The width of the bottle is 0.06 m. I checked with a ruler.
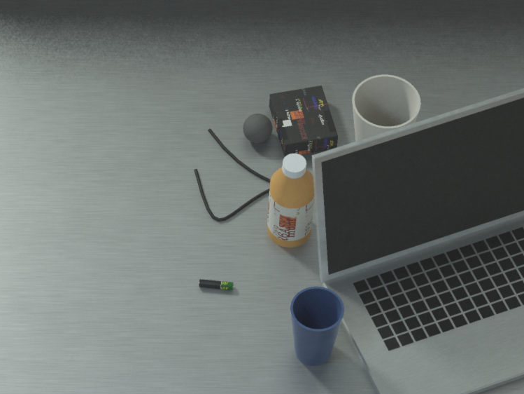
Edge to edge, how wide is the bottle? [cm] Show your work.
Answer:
Actual size = 6.0 cm, as given
There's nothing to calculate: the width is 6.0 cm.
